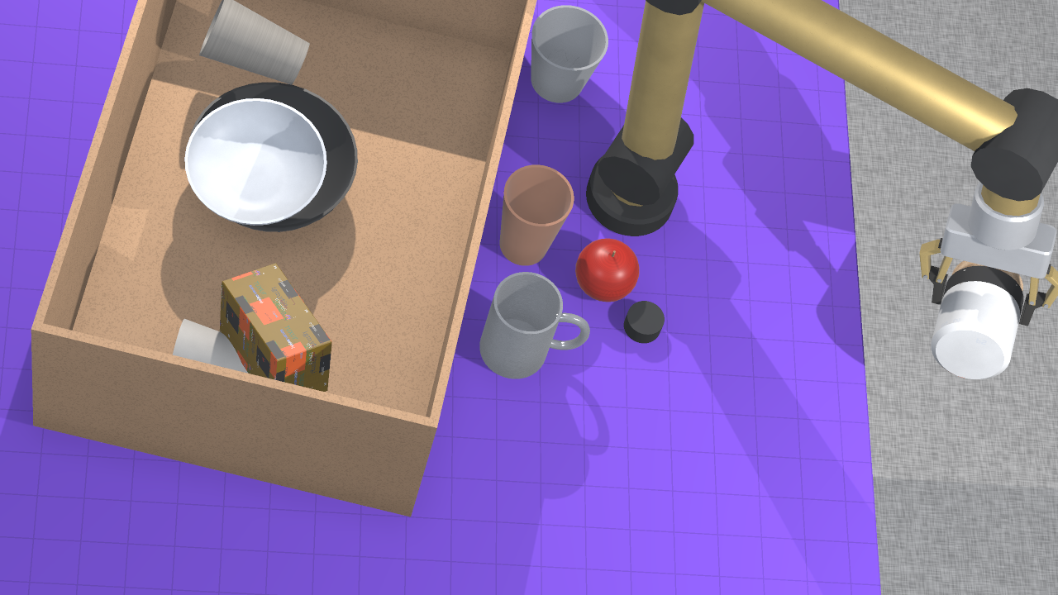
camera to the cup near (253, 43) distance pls 2.84 m.
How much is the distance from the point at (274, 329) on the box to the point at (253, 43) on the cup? 0.36 m.
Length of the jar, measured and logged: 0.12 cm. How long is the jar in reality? 0.12 cm can't be right. It looks like about 0.12 m.
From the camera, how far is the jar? 2.73 m.
